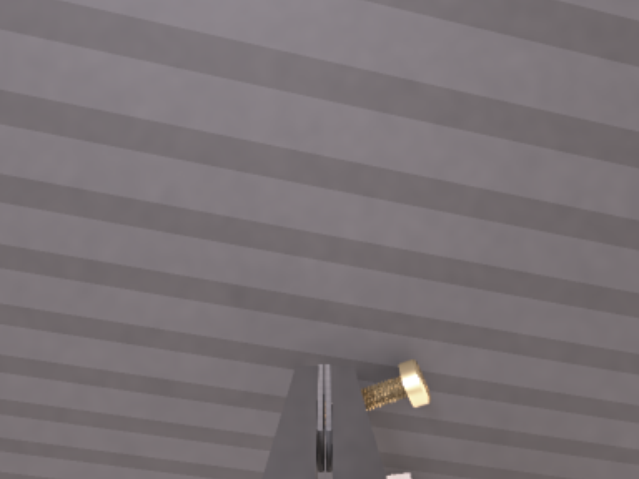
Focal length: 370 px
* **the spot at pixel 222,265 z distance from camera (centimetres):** 12
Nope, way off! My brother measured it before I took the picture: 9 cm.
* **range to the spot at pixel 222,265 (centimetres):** 9
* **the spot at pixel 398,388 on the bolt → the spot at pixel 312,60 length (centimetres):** 8
